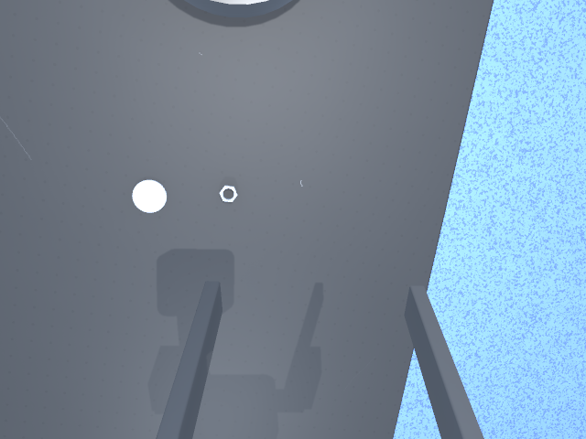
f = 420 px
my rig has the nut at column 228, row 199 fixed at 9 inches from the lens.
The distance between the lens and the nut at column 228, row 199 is 9 inches.
